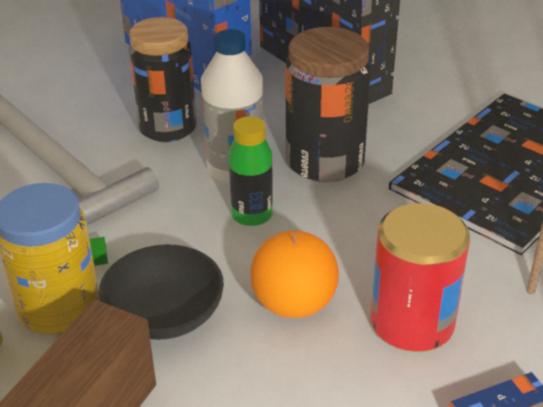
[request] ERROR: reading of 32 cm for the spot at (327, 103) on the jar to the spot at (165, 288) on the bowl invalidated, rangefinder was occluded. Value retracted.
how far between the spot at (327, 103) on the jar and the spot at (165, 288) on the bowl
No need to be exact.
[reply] roughly 24 cm
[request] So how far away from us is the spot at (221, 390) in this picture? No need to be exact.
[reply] roughly 74 cm
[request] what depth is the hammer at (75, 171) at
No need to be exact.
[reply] roughly 93 cm
